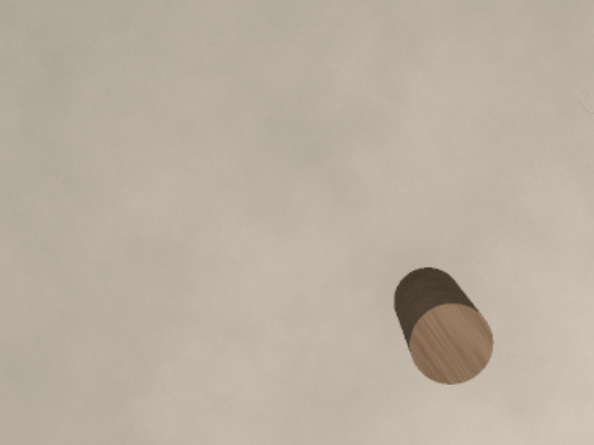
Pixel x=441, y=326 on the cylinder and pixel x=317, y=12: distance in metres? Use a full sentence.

Pixel x=441, y=326 on the cylinder and pixel x=317, y=12 are 0.119 m apart.

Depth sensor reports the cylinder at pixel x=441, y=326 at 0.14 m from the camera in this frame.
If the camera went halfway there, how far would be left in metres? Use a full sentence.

That would be 0.07 m.

